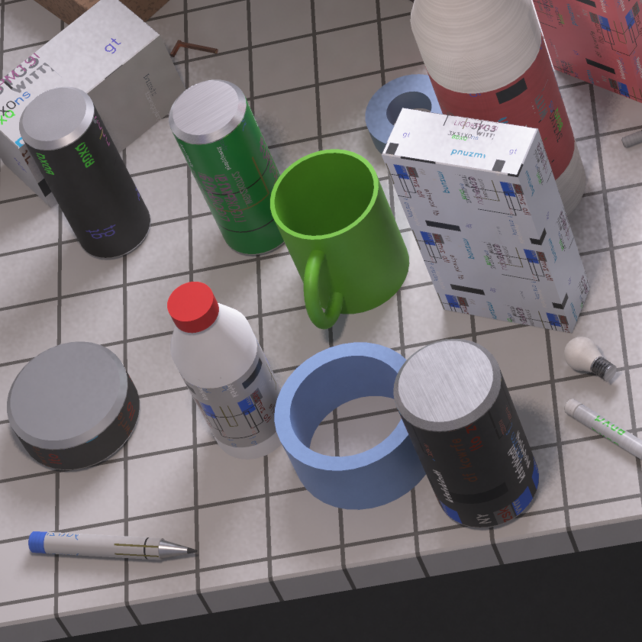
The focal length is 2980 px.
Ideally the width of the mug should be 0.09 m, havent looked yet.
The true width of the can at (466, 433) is 0.06 m.
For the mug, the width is 0.07 m.
